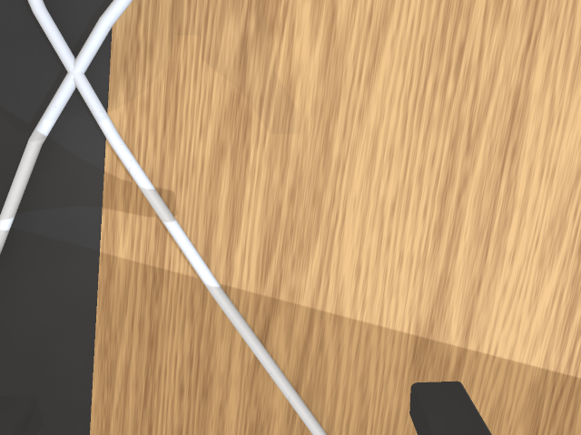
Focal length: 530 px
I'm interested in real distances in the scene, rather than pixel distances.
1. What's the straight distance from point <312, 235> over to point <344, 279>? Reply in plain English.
A string stretched from point <312, 235> to point <344, 279> would measure 1.8 cm.
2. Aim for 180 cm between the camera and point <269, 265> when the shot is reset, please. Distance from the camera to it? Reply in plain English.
The range from the camera to point <269, 265> is 17.4 cm.
